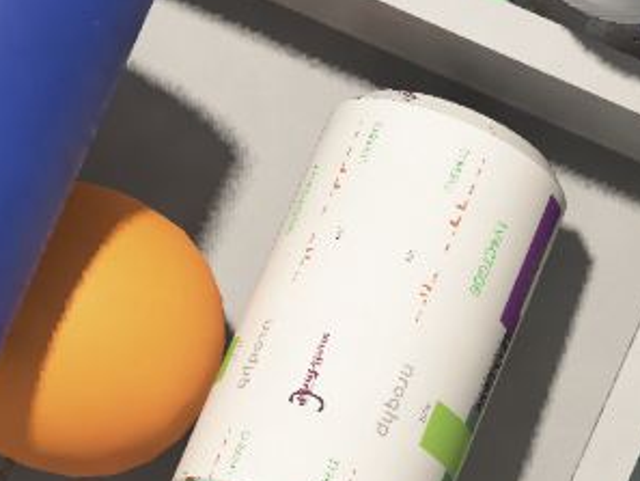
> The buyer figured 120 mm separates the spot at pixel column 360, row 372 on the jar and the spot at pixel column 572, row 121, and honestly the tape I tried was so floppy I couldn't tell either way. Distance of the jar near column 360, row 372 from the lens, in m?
1.037 m.
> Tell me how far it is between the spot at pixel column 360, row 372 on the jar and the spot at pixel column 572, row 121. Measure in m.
0.11 m.
